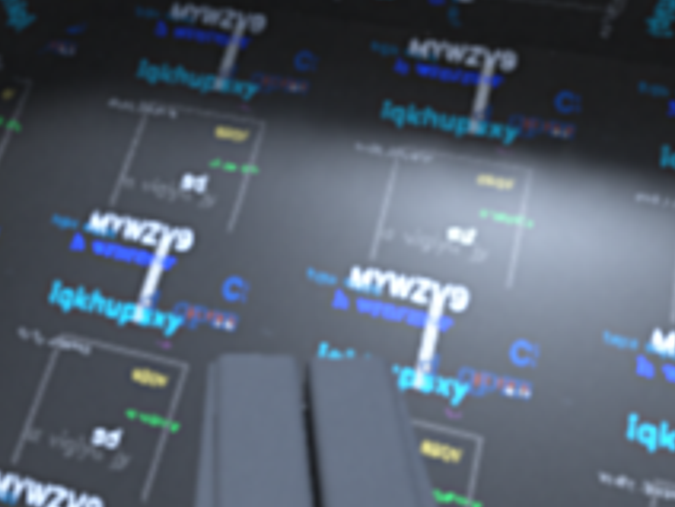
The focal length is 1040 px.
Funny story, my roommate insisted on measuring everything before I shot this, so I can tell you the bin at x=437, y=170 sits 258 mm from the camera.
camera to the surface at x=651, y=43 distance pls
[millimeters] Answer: 260 mm
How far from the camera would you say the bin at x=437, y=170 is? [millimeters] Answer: 258 mm
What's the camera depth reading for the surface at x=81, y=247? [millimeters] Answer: 254 mm
